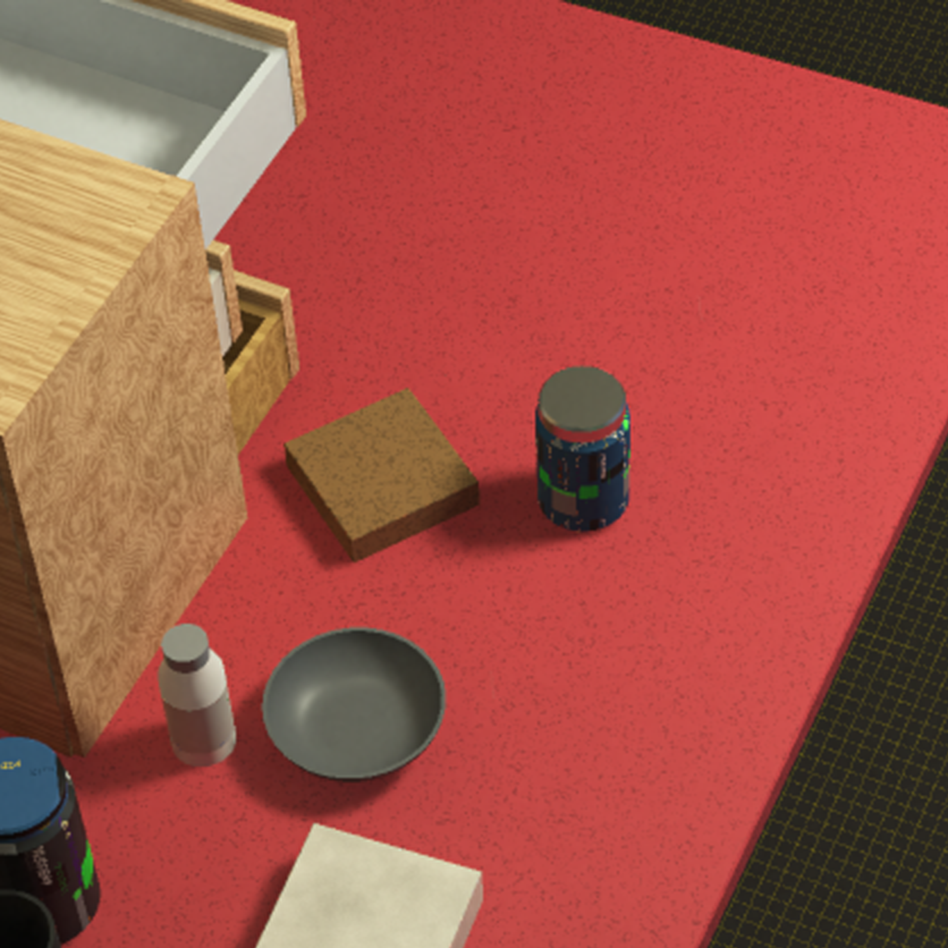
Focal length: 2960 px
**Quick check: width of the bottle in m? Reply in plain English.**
0.04 m

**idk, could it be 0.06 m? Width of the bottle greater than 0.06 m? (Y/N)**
N

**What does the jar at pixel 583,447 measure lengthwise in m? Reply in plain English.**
Estimated 0.12 m.

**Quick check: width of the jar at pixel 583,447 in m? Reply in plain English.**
Approximately 0.06 m.

